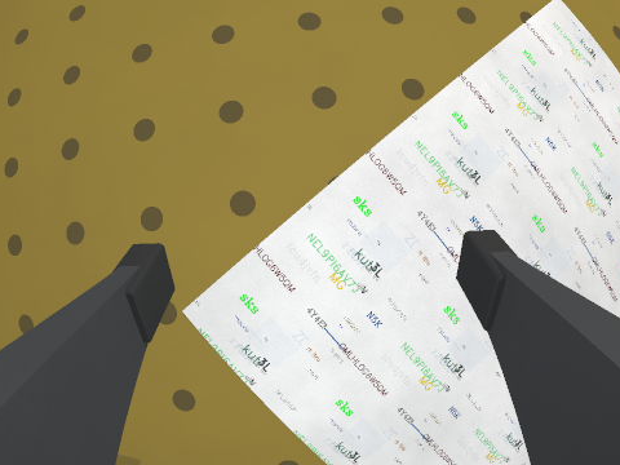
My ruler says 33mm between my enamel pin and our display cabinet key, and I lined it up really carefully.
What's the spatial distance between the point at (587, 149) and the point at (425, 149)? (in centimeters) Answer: About 10.6cm
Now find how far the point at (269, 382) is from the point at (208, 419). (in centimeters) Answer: About 3.7cm
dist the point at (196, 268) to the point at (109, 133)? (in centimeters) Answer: About 8.3cm
